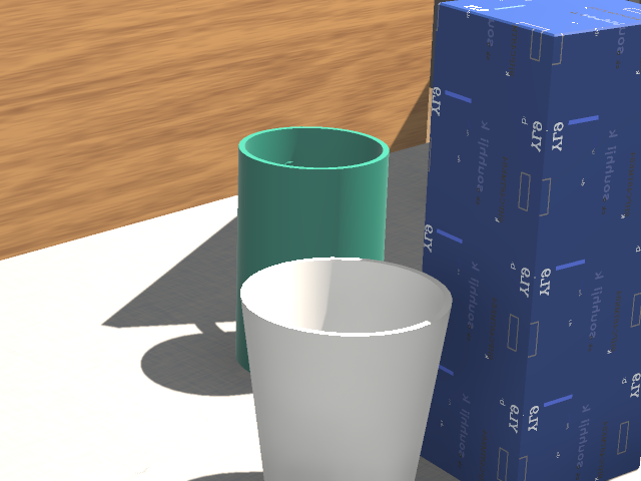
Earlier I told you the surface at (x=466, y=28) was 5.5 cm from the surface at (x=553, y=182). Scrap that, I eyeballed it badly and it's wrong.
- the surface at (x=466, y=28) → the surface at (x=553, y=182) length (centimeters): 7.4
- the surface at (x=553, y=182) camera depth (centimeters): 63.5
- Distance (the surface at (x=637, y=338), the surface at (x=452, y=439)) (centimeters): 9.3
